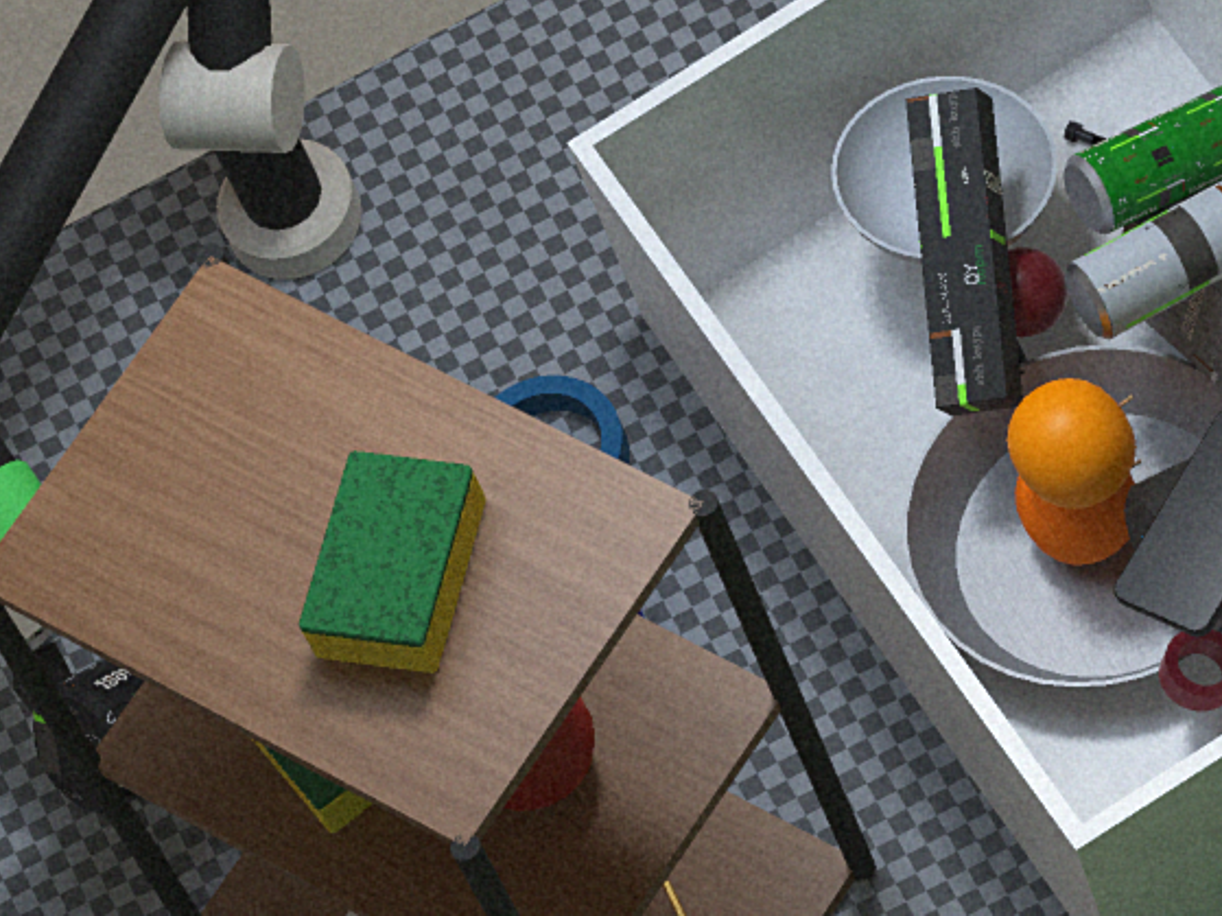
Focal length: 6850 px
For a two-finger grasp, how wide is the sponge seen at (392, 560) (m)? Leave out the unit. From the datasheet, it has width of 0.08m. 0.08
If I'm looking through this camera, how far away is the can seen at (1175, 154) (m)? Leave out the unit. 4.19
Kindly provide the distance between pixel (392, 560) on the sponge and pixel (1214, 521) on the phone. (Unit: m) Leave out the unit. 0.57
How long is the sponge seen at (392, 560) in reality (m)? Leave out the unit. 0.12
